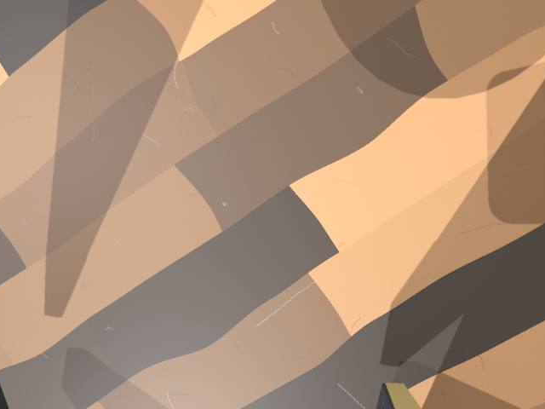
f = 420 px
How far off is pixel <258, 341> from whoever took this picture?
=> Roughly 11.9 cm
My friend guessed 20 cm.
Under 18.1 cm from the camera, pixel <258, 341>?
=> Yes
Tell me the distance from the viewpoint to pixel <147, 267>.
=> Roughly 11.7 cm
